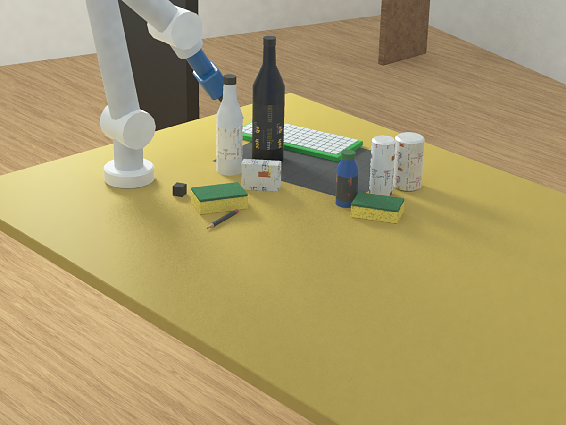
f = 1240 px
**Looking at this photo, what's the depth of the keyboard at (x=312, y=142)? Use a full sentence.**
Seen from the camera, the keyboard at (x=312, y=142) lies at a depth of 303 cm.

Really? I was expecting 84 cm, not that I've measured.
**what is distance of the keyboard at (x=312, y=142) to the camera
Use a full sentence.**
The camera is separated from the keyboard at (x=312, y=142) by 303 cm.

